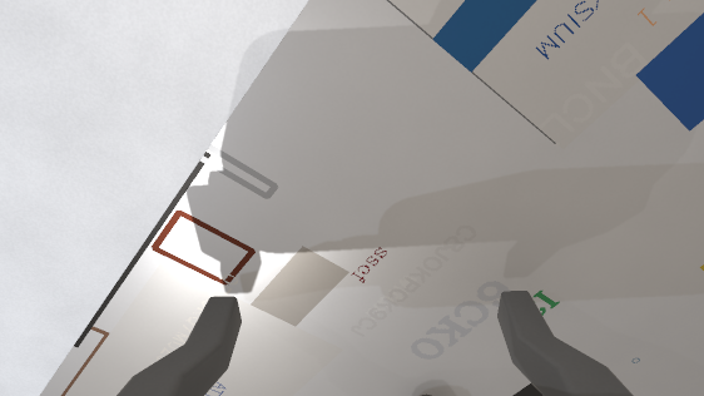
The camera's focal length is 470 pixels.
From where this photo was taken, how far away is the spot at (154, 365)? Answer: 12.8 cm
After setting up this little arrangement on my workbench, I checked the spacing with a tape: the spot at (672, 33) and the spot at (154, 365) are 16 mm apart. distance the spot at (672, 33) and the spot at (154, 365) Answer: That 16 mm doesn't fit this picture. I'd estimate 16 cm.
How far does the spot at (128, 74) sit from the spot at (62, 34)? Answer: 1.6 cm
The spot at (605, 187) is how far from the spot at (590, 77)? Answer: 3.7 cm
